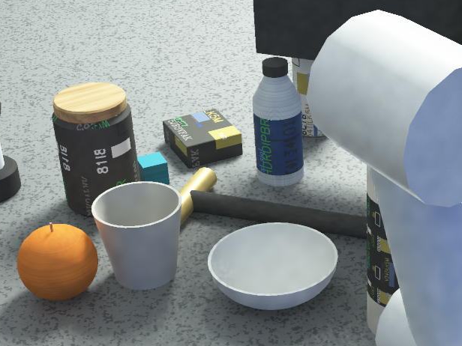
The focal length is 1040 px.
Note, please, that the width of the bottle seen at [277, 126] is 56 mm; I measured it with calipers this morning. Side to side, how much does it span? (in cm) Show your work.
Physical size = 5.6 cm (from the question)
Answer: 5.6 cm
